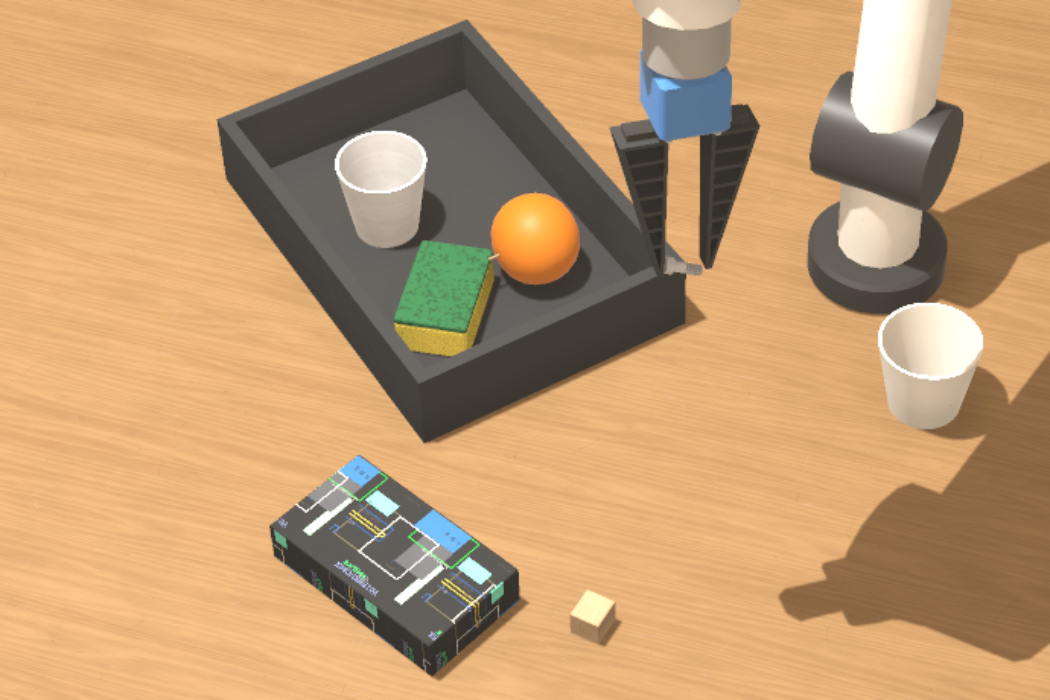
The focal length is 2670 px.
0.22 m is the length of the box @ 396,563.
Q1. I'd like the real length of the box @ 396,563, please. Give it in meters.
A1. 0.22 m

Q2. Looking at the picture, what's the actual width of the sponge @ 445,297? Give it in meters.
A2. about 0.08 m

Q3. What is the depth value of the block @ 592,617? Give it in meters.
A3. about 2.48 m

